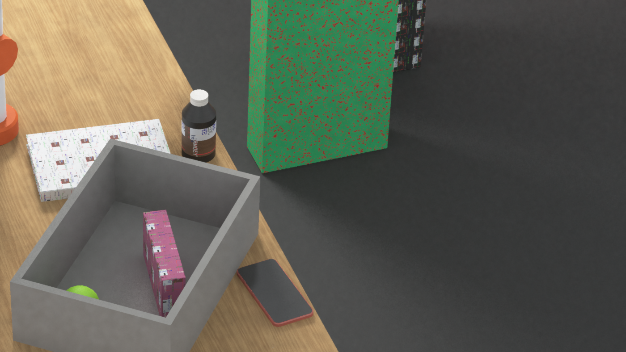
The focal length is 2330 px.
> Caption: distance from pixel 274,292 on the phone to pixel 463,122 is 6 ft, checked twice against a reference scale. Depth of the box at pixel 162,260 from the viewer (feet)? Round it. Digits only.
13
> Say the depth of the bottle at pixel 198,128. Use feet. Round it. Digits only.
14
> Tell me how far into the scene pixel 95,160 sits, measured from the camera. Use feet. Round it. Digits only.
13
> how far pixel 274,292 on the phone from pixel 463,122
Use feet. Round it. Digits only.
6
